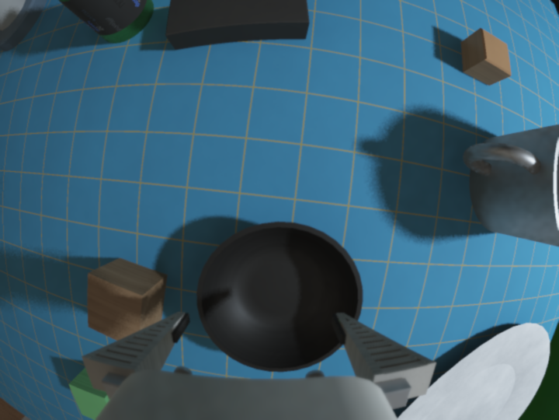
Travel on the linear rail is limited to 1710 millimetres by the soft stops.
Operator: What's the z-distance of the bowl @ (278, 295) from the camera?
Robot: 170 millimetres
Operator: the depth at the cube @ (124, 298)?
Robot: 132 millimetres
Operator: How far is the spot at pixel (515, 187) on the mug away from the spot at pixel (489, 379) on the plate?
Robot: 225 millimetres
